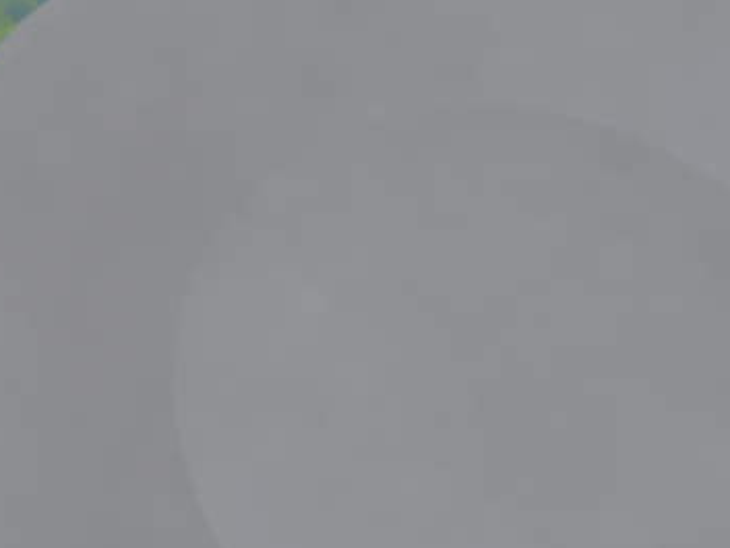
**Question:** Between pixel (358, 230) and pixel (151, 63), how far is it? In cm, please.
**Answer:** 5.2 cm

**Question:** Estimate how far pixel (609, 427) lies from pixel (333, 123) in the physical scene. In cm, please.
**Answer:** 8.3 cm

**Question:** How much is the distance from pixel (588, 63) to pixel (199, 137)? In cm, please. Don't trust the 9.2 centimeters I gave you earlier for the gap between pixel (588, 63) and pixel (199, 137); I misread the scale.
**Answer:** 8.7 cm

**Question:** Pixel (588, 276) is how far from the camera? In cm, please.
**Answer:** 28.1 cm

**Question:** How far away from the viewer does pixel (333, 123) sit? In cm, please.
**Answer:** 29.2 cm

